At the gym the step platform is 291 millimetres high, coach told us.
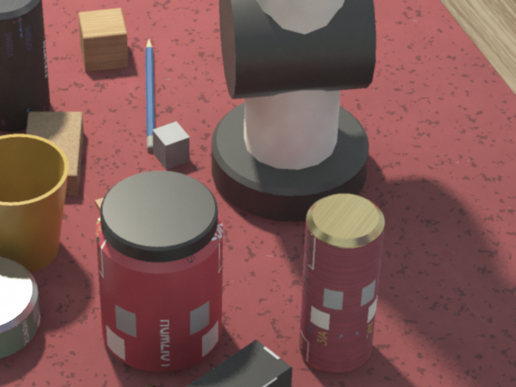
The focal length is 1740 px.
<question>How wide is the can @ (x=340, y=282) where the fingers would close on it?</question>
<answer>52 millimetres.</answer>
